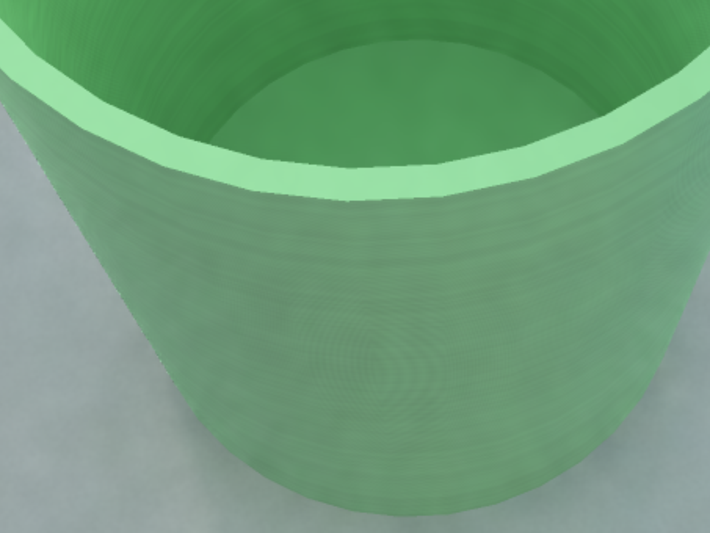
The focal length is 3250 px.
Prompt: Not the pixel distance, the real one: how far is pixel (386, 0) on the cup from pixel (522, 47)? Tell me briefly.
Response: About 0.7 inches apart.

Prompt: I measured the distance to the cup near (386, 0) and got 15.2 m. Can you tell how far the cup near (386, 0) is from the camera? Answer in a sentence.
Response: 15.2 m can't be right. It looks like about 15.2 inches.

